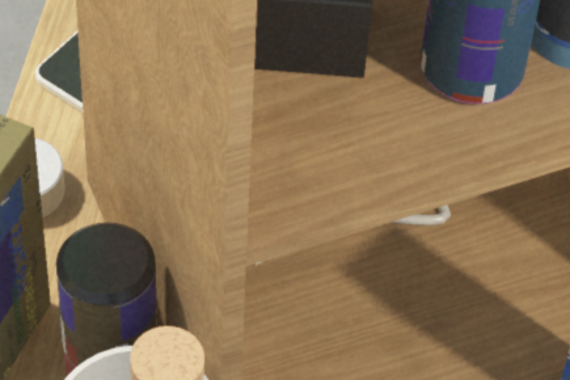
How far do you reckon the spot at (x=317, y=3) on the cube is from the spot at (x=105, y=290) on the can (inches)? roughly 7.6 inches
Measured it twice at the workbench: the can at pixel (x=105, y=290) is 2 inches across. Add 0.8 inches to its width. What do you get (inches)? It works out to 2.8 inches.
